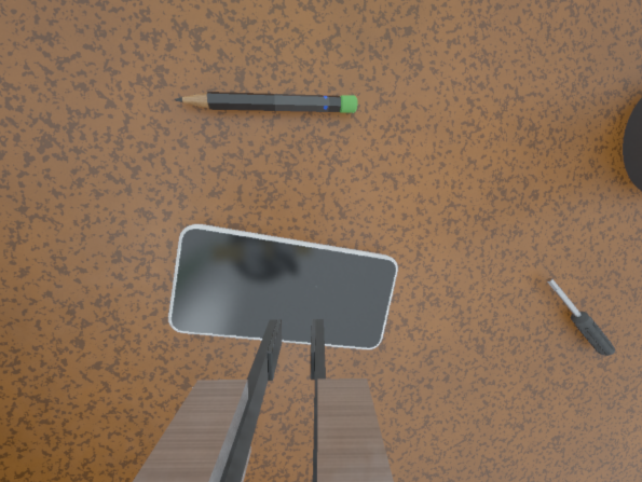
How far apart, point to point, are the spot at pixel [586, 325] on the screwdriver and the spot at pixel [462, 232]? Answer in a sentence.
It comes to 13.3 cm.
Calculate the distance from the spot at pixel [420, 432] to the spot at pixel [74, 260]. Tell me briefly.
roughly 27.2 cm
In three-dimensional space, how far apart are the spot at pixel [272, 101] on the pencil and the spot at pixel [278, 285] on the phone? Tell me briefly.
11 cm
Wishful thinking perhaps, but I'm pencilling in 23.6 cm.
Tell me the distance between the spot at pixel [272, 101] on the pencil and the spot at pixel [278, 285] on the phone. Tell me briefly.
Around 11 cm.
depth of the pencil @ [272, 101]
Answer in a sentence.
Its depth is about 16 cm.
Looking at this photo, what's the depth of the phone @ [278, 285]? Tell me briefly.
Roughly 17.7 cm.
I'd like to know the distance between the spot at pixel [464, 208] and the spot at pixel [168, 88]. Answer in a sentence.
The distance is about 20.5 cm.
